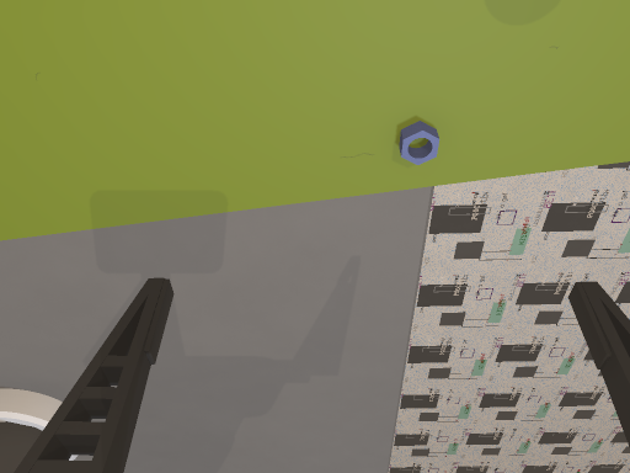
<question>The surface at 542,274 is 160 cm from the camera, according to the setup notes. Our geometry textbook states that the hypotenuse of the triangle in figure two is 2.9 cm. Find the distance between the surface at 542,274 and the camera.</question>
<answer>According to the information above, 160 cm.</answer>
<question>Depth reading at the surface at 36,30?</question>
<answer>The camera is 20.7 cm from the surface at 36,30.</answer>
